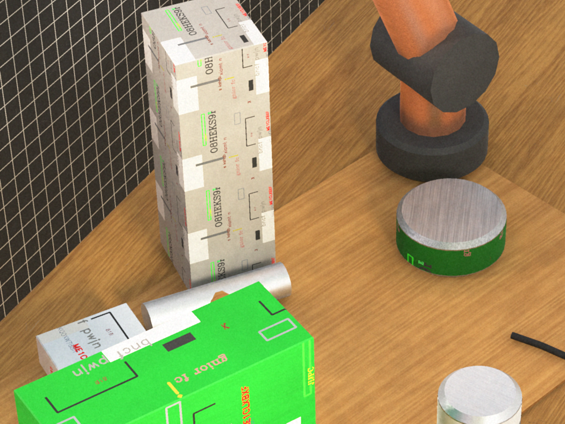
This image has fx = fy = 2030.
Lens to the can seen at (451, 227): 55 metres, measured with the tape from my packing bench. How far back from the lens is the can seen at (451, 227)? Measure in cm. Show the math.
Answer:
55 metres can't be right, so I'll go by the picture.
Actual size: about 8.4 cm
Endpoints: (396, 227), (506, 227)
Size in the image = 506 - 396 = 110 px
Distance = focal length * actual size / size in the image = 2030 * 8.4 / 110 = 155.0 cm
